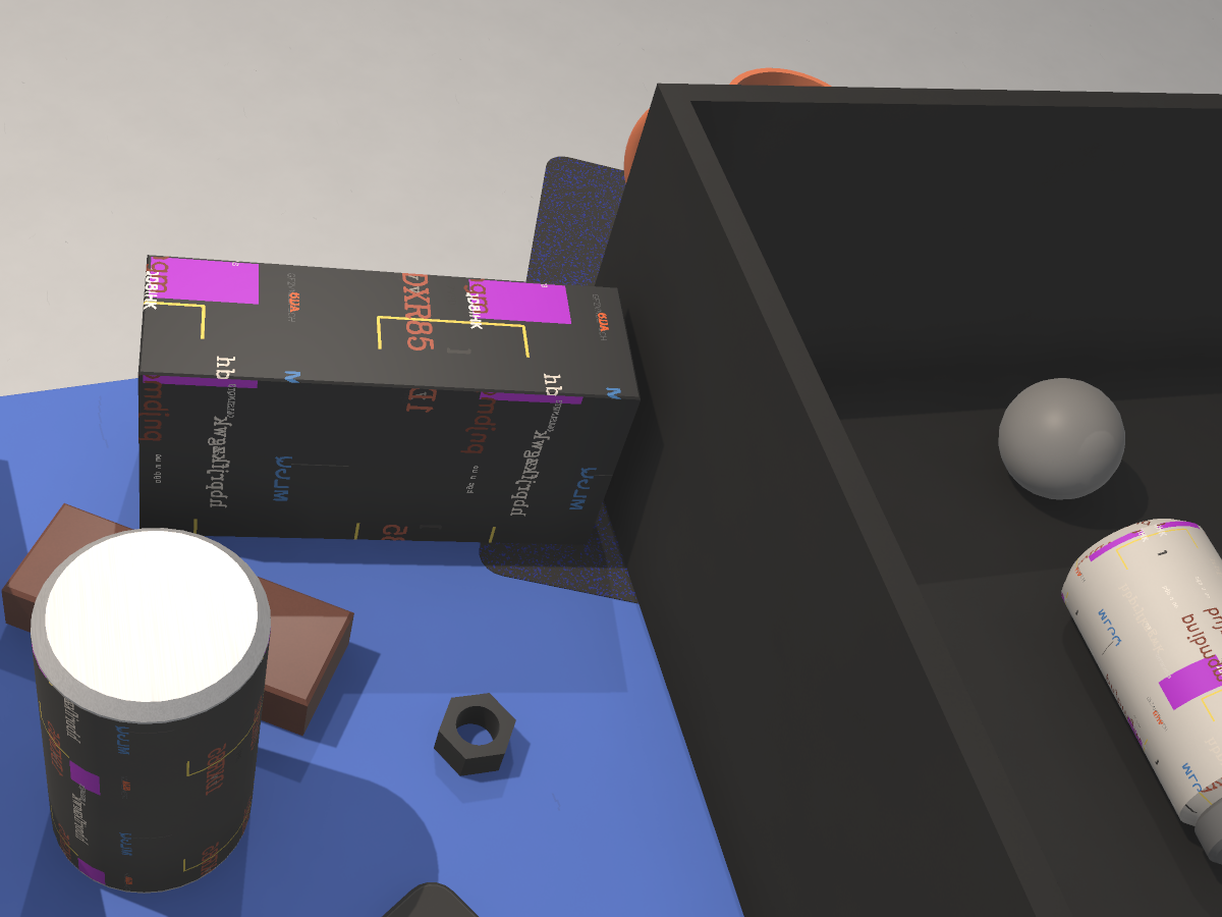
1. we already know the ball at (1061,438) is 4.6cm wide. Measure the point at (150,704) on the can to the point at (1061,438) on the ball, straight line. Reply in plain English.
I get 35.7cm.
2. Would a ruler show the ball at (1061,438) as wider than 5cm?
No.
